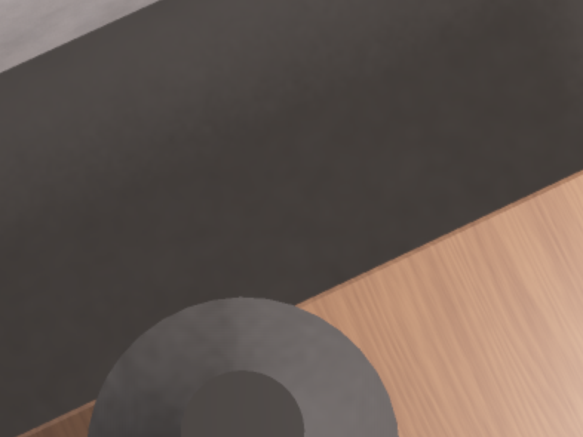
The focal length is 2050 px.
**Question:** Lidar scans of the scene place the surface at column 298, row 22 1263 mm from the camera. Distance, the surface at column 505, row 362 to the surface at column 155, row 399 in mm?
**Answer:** 255 mm

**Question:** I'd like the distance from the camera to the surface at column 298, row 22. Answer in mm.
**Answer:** 1263 mm

